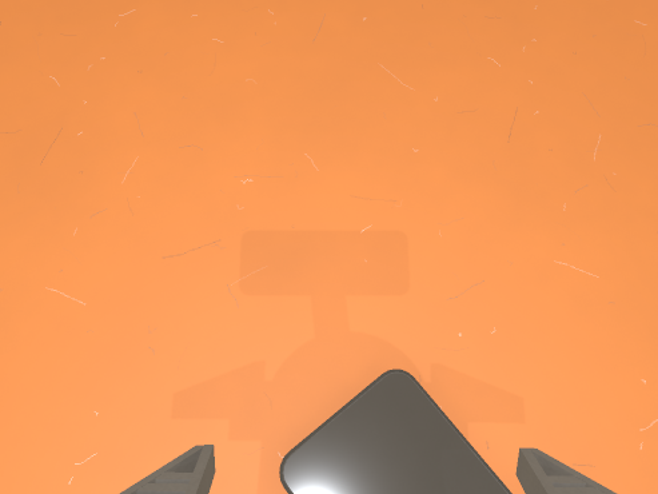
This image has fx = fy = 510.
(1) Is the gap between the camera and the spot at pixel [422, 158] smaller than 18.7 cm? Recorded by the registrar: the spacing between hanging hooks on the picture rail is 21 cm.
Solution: no
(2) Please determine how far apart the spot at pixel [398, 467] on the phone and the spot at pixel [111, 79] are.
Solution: 25.4 cm
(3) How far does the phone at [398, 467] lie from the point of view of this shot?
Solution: 21.1 cm
